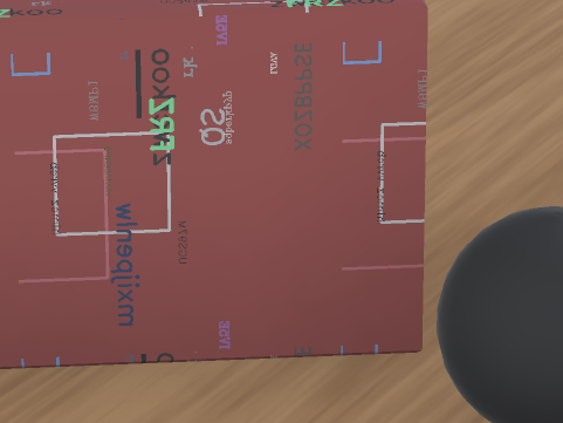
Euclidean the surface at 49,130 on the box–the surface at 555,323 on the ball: 9.7 centimetres.
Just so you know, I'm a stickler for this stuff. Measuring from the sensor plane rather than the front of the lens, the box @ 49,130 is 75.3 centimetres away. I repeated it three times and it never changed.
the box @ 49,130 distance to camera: 75.3 centimetres.
